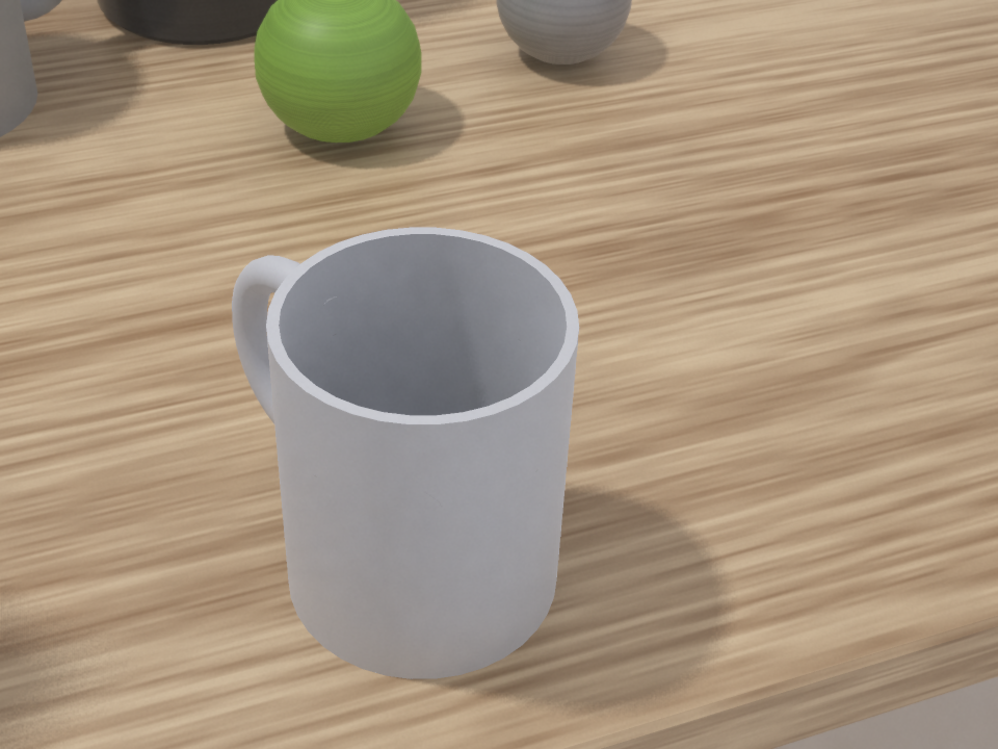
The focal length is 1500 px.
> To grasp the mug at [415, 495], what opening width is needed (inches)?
2.9 in
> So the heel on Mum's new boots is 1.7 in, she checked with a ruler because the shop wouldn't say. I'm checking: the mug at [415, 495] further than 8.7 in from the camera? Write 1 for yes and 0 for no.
1
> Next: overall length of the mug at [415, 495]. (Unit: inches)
4.6 in
